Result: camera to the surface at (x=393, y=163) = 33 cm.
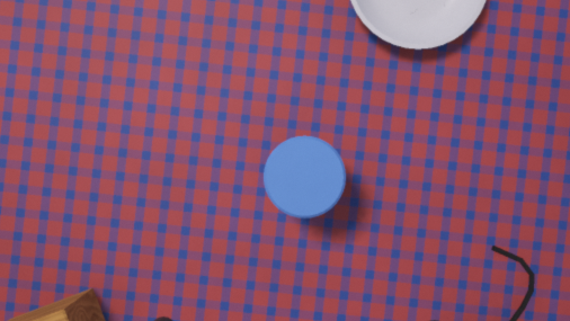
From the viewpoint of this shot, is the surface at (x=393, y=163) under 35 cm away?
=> Yes
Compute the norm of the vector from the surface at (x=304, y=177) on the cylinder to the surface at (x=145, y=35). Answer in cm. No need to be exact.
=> 14 cm
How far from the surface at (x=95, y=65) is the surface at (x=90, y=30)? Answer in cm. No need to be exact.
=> 2 cm
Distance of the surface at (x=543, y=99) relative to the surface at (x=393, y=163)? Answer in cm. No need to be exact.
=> 10 cm
